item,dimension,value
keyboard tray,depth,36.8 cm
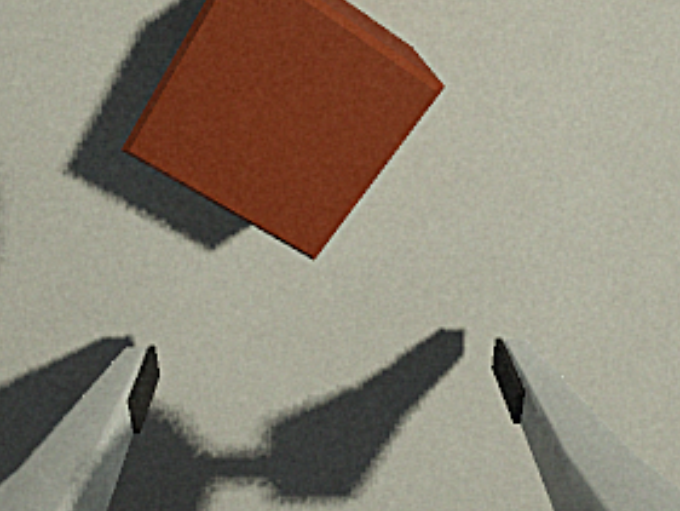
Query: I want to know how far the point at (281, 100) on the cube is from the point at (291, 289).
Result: Somewhere around 8 cm.
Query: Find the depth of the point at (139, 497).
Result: Looks like 21.5 cm.
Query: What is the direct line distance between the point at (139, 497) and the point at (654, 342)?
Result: I get 17.6 cm.
